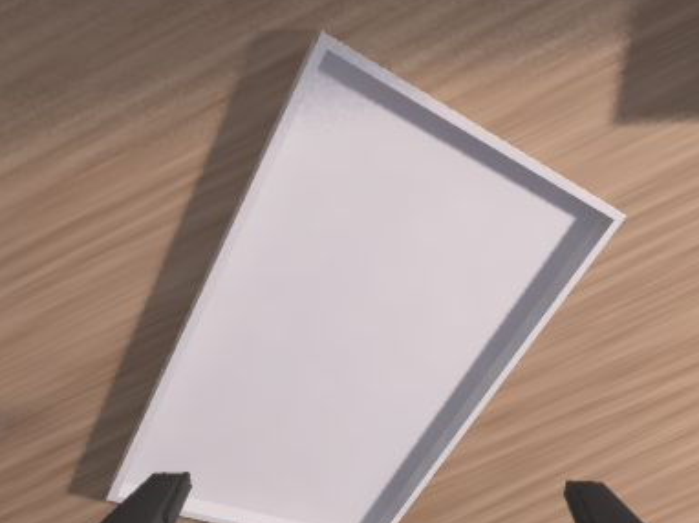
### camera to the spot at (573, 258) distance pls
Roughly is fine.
about 21 centimetres

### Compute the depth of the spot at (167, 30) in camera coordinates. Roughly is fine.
about 17 centimetres

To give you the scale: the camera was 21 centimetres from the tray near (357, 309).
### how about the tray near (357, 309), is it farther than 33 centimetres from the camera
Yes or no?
no

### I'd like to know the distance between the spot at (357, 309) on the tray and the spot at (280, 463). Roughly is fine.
about 8 centimetres

